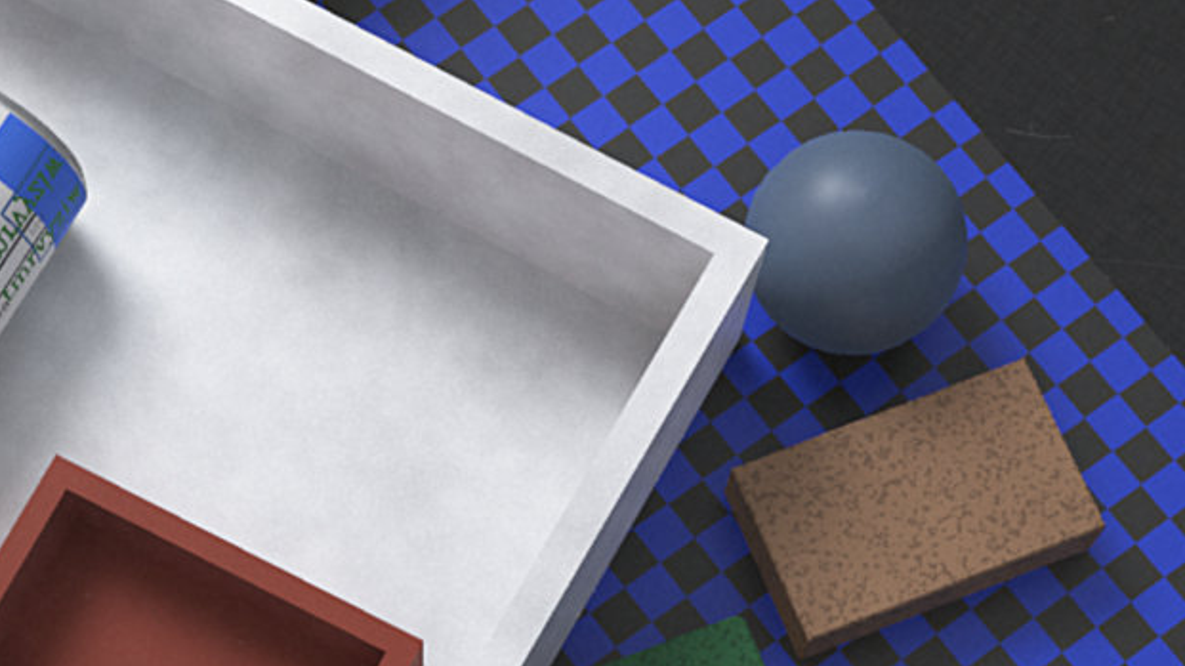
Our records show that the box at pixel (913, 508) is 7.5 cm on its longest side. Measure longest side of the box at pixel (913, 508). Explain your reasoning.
Actual span ≈ 7.5 cm, as given
There's nothing to calculate: the length is 7.5 cm.
